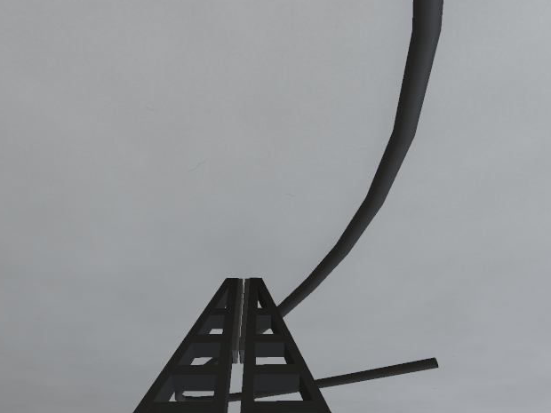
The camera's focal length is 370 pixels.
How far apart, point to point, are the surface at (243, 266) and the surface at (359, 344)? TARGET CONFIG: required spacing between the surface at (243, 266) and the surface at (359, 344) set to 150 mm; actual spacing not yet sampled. 90 mm
